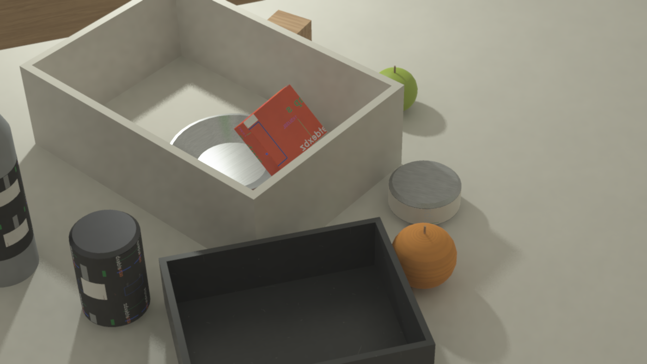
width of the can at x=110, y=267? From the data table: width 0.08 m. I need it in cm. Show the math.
Physical span = 8.0 cm (given)
No estimate is needed, so the answer is 8.0 cm.
